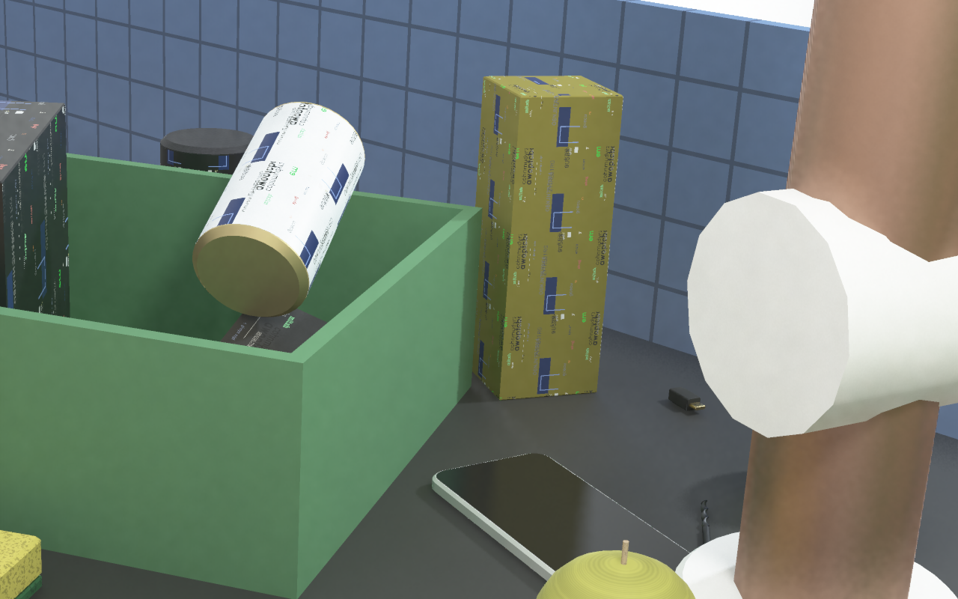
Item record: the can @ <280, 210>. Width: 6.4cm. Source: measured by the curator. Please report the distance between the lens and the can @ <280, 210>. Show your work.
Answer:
Actual size ≈ 6.4 cm, as given
Endpoints: (228, 183), (333, 235)
Size in pixels = √((333 - 228)² + (235 - 183)²) = 117 px
Focal length ≈ 1560 px
Depth = focal length × actual size / size in pixels = 1560 × 6.4 / 117 = 85.3 cm
